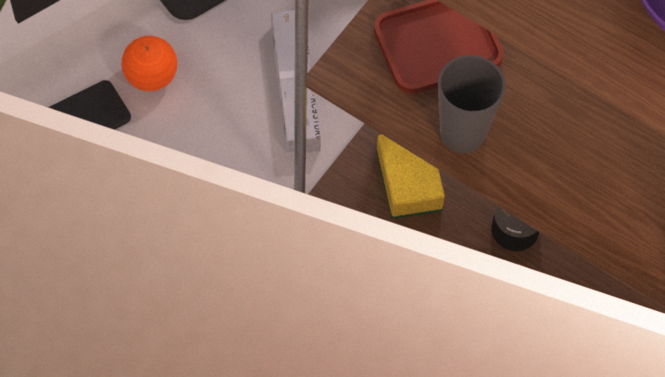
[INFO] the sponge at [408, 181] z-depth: 216 centimeters
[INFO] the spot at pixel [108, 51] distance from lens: 229 centimeters
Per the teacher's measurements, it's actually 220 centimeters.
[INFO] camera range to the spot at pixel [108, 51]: 220 centimeters
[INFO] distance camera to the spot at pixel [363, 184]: 212 centimeters
